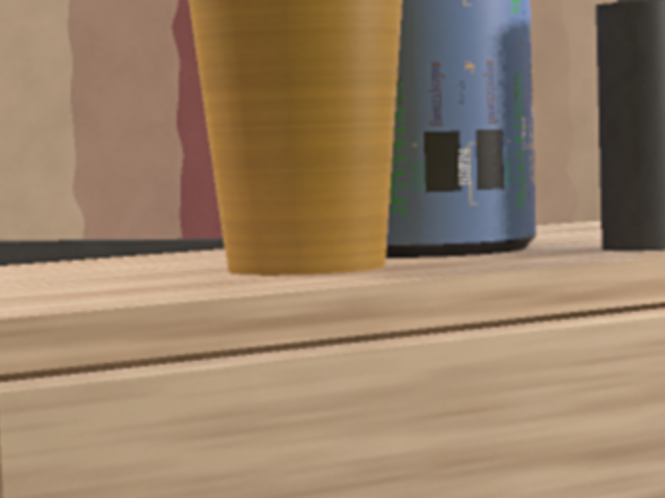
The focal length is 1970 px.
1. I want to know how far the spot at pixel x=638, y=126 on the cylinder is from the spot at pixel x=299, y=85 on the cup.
I get 12.6 cm.
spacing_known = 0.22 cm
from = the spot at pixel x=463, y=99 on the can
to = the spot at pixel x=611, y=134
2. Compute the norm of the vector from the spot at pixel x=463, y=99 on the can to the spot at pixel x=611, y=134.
0.22 cm can't be right. It looks like about 5.1 cm.
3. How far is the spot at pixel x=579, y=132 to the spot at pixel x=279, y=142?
Approximately 288.7 cm.
